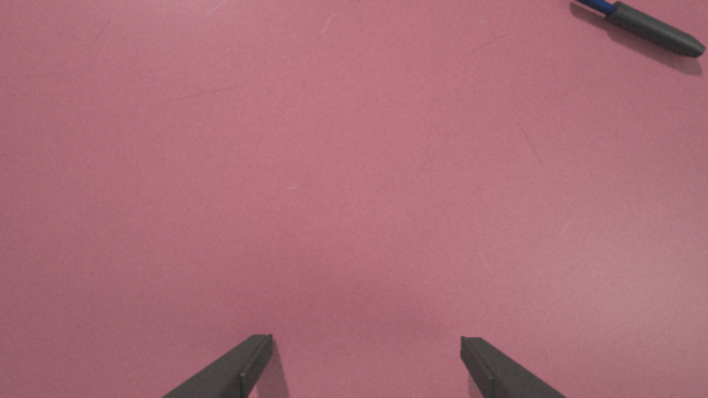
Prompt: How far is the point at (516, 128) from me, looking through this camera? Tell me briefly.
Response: Looks like 6.1 inches.

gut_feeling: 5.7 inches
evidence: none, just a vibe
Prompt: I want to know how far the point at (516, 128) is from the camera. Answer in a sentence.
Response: It's 6.1 inches away.

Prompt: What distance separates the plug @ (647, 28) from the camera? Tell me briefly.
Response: 6.2 inches.

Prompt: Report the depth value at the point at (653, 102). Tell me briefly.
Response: Depth: 6.5 inches.

